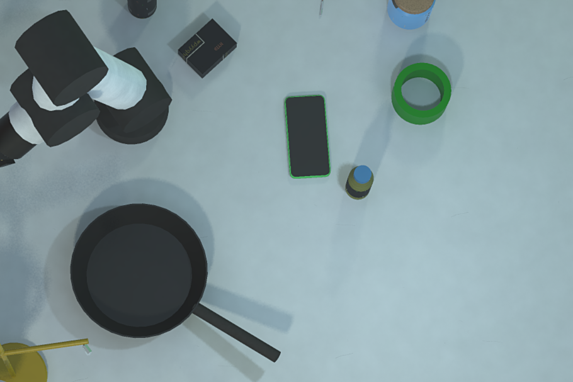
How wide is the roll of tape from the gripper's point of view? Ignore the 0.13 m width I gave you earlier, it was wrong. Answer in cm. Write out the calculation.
Depth ~ 366.9 cm
Edge pixels: (395, 81), (447, 105)
Size in pixels = sqrt((447 - 395)**2 + (105 - 81)**2) = 57 px
Focal length ~ 2070 px
Actual size = depth * size in pixels / focal length = 366.9 * 57 / 2070 = 10.1 cm
